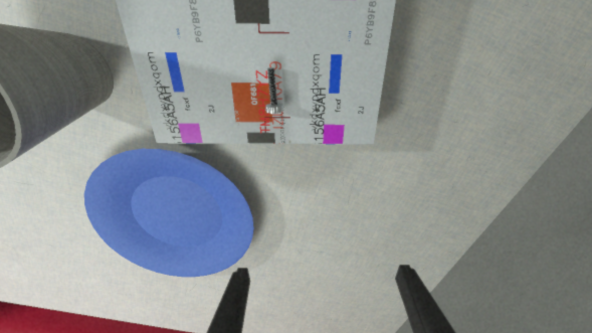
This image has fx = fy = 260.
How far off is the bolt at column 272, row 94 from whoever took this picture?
Close to 8.3 in.
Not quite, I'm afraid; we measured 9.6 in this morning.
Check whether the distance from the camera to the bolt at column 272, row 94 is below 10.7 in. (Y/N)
Y.
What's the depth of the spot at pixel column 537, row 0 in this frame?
Depth: 9.7 in.
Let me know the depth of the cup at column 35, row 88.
That's 7.6 in.
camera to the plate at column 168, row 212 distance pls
Depth: 14.6 in.
